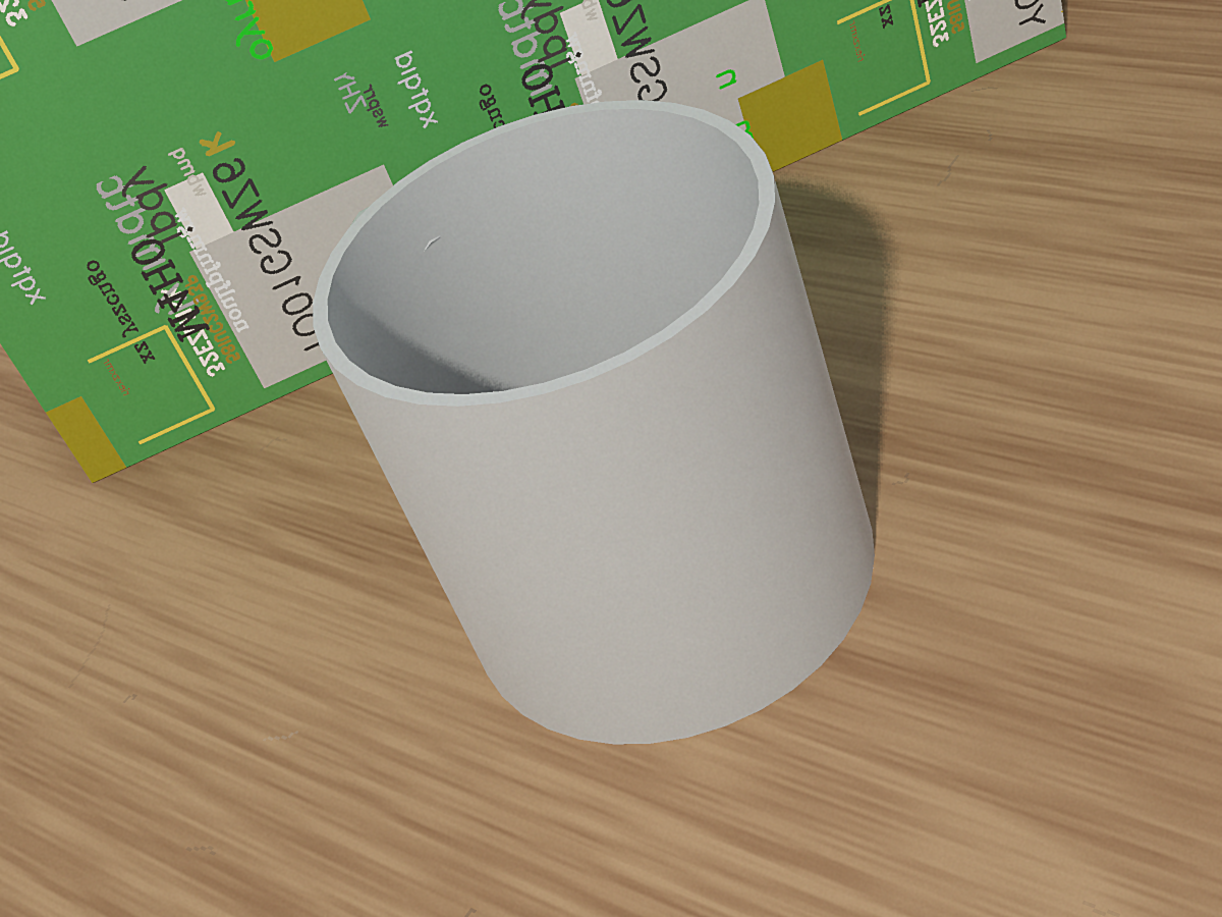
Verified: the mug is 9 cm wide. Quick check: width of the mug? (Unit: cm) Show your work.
Physical span = 9.0 cm (given)
So the width is 9.0 cm.
